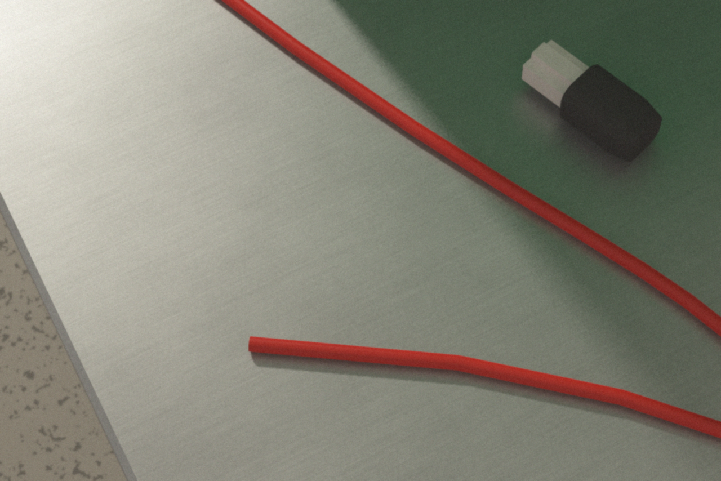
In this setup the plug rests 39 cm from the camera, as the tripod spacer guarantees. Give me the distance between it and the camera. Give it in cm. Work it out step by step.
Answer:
Distance from the camera = 39.0 cm (your figure)
There's nothing to calculate: the depth is 39.0 cm.
